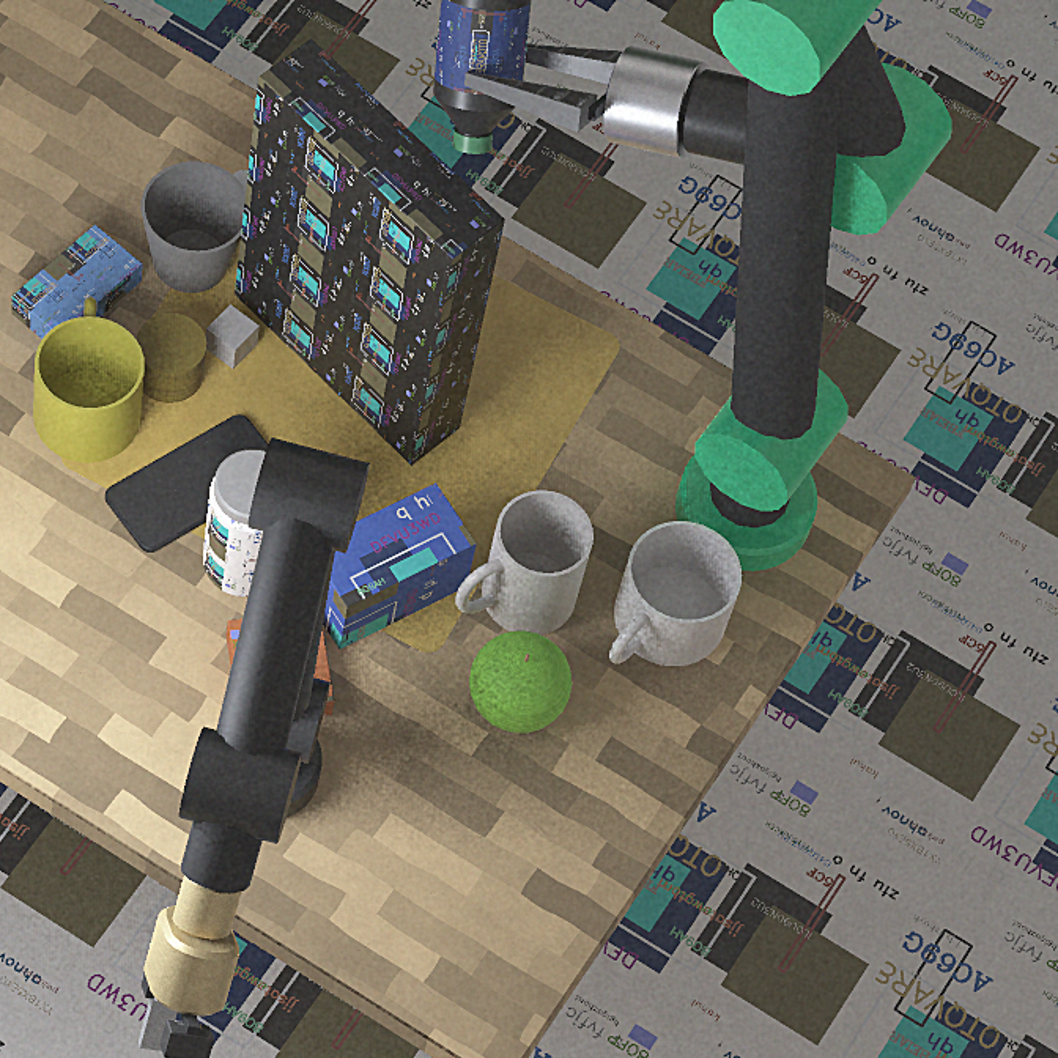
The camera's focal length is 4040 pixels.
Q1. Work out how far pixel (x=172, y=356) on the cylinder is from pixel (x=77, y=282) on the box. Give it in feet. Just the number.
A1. 0.4

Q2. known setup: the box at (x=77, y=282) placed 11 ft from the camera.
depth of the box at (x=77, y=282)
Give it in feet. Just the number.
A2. 11

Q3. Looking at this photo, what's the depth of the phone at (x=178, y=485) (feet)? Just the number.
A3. 10.8

